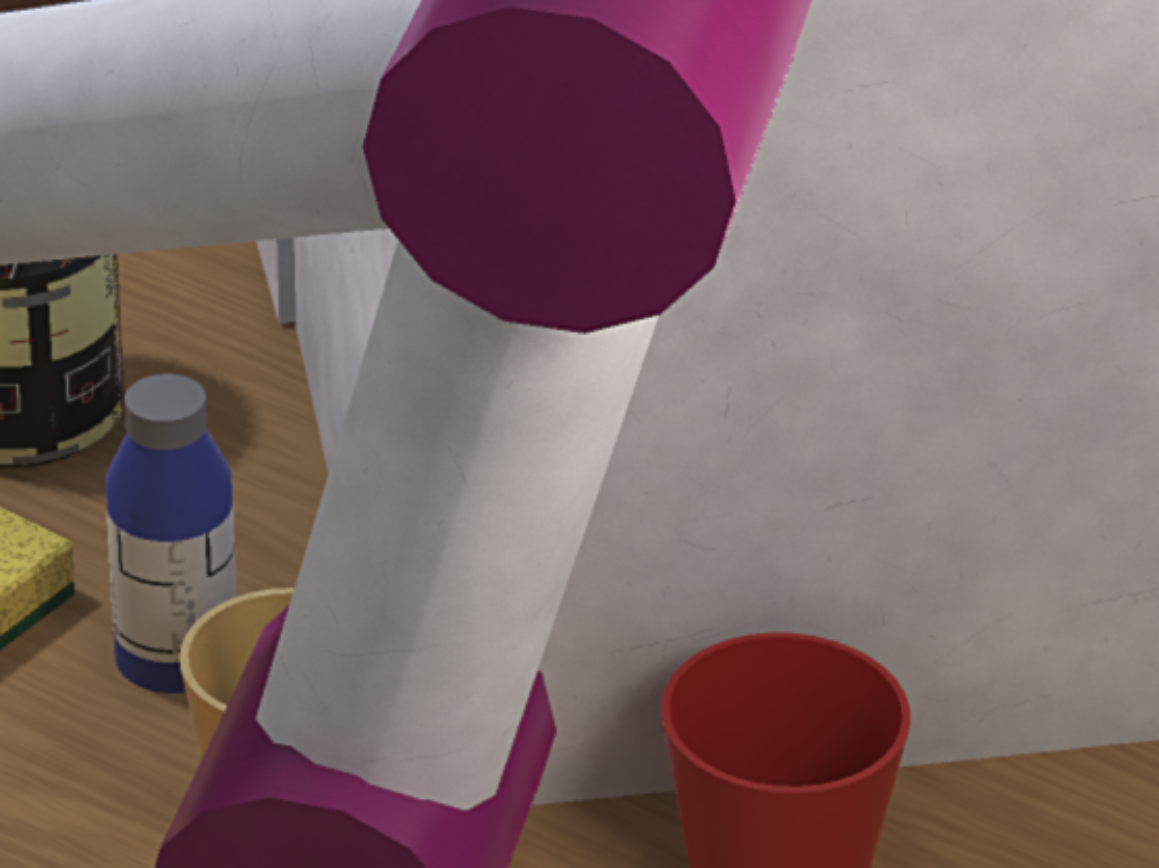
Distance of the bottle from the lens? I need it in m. 1.69 meters.
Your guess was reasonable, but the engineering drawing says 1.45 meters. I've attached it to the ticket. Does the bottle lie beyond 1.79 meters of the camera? Nope.
